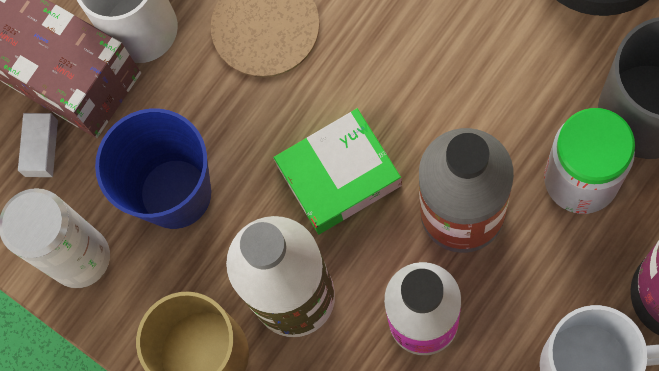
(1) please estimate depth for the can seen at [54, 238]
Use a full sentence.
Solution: The can seen at [54, 238] is at a depth of 0.939 metres.
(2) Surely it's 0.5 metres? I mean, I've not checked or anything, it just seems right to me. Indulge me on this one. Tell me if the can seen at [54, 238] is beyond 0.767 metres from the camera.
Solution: Yes
